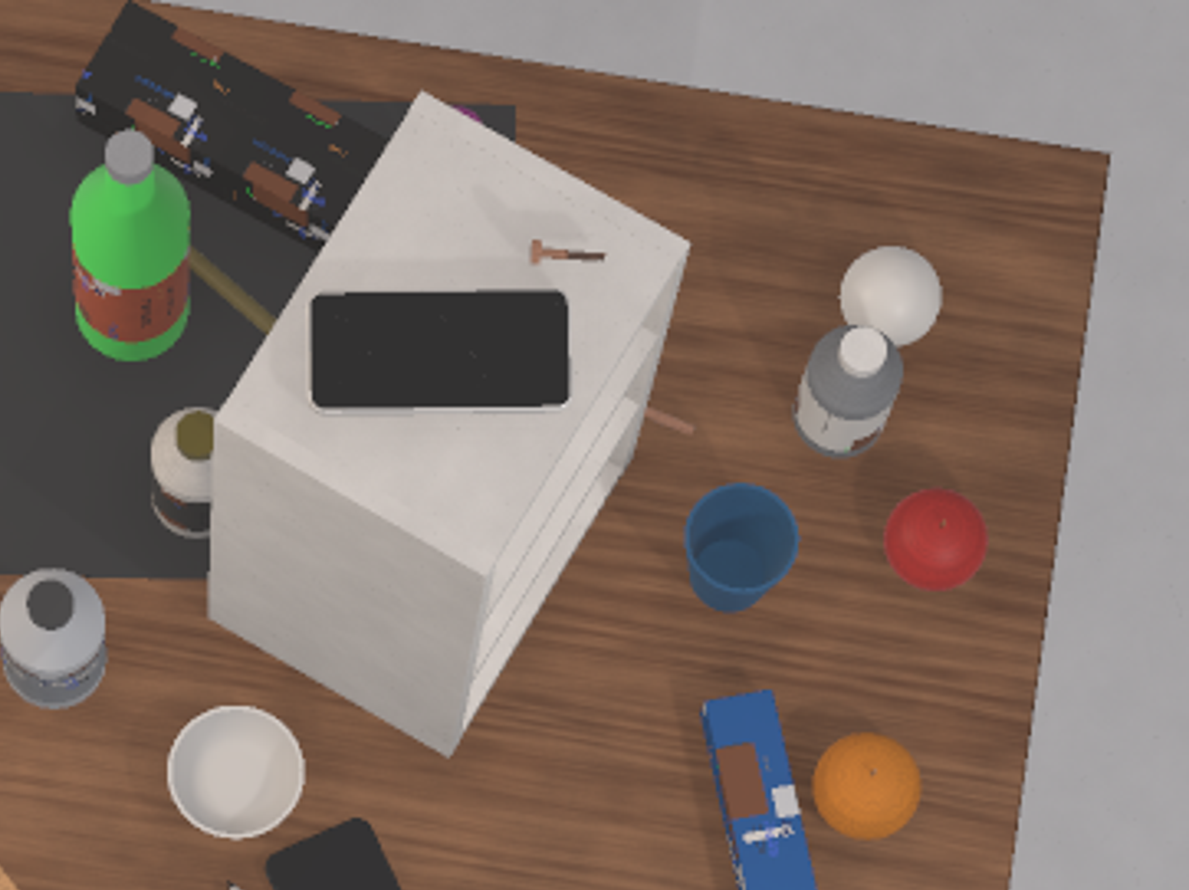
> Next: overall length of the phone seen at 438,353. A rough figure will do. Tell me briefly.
It's about 15 cm long.
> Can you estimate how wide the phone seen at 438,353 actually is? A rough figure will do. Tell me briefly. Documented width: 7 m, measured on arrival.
7 m can't be right. It looks like about 7 cm.
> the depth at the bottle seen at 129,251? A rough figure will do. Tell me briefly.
Close to 361 cm.
